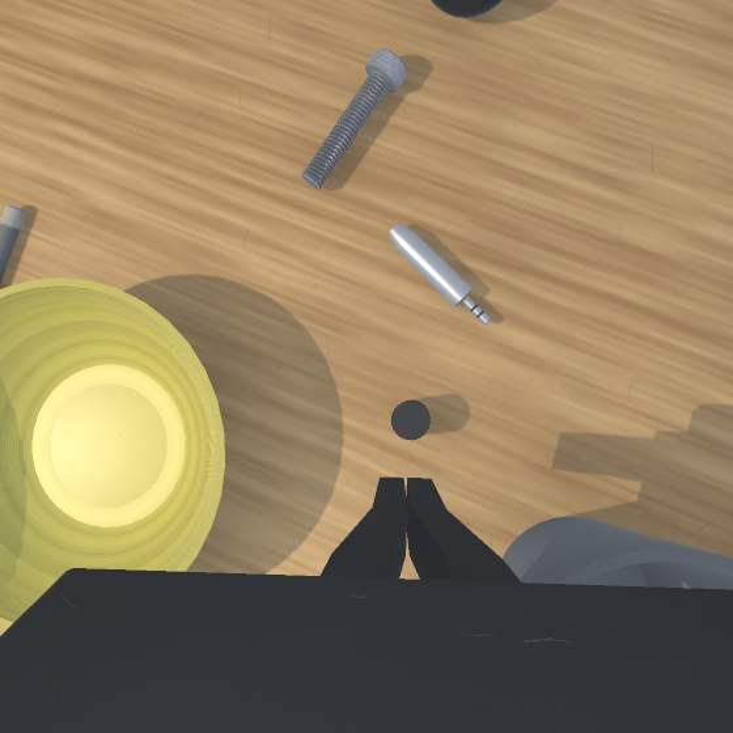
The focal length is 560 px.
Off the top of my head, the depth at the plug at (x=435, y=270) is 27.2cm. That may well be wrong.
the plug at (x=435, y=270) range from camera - 22.2cm
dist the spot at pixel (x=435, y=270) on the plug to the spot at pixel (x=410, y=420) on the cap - 6cm
